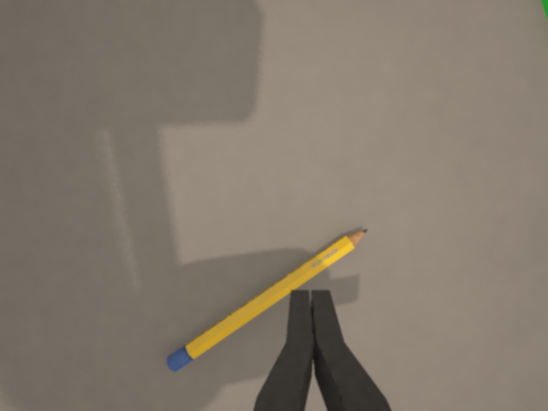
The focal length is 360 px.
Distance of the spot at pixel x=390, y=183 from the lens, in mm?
I'd say 164 mm.
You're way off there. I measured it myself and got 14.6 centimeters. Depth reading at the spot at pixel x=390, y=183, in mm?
The depth is 146 mm.
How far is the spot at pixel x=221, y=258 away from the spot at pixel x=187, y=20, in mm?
79 mm
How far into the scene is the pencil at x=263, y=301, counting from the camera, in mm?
The camera is 141 mm from the pencil at x=263, y=301.
